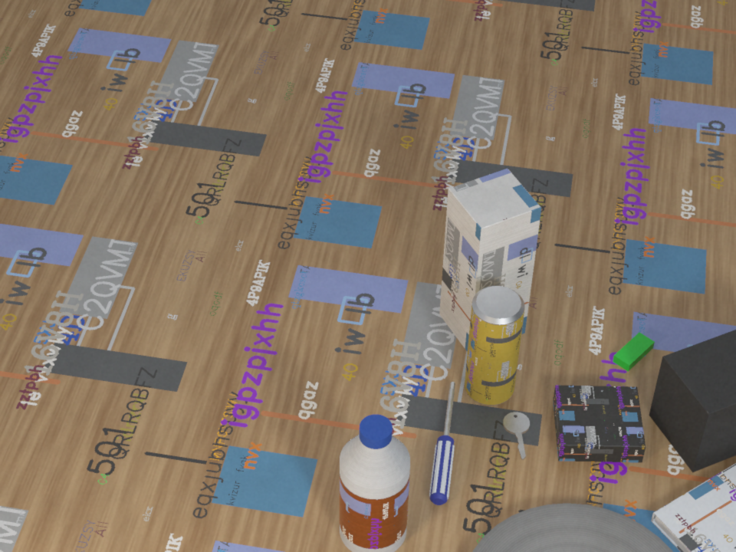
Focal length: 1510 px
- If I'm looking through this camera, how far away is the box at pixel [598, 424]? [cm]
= 154
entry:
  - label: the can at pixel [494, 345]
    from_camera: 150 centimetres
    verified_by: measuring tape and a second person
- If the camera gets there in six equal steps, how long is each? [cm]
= 25
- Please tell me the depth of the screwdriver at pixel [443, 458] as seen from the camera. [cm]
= 150
